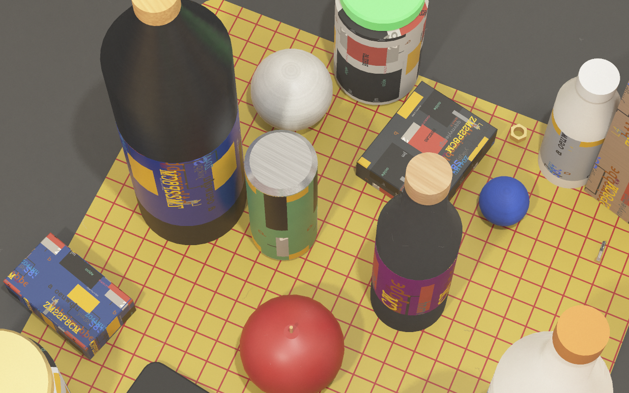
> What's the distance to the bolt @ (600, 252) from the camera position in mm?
I'd say 1179mm.
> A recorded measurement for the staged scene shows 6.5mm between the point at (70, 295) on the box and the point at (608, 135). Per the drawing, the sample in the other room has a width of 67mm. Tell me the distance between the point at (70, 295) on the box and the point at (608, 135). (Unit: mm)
I think there's been a mix-up: it looks like 425mm, not 6.5mm.
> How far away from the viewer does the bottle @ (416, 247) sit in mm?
The depth is 1015mm.
